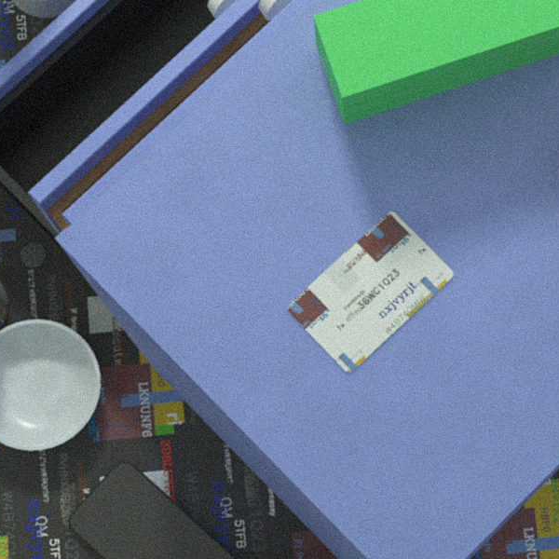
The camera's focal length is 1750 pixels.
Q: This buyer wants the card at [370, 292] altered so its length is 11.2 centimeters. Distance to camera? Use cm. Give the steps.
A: True size ≈ 8.6 cm
Endpoints: (317, 341), (423, 241)
Size in pixels = √((423 - 317)² + (341 - 241)²) = 146 px
Distance = focal length × true size / size in pixels = 1750 × 8.6 / 146 = 103.1 cm
